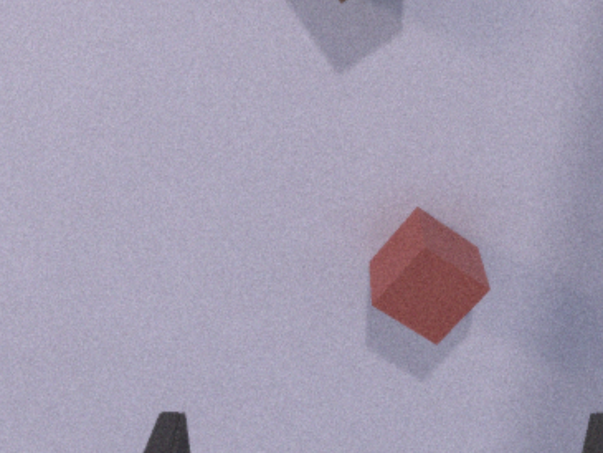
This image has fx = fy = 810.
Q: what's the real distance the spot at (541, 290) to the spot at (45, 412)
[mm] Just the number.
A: 215
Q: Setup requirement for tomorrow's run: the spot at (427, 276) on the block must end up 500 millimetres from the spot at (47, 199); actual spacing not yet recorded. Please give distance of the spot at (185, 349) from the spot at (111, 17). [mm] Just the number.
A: 136
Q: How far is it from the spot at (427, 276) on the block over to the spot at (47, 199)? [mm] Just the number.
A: 142
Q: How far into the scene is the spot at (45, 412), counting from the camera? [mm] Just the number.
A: 355
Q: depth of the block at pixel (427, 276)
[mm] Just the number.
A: 280
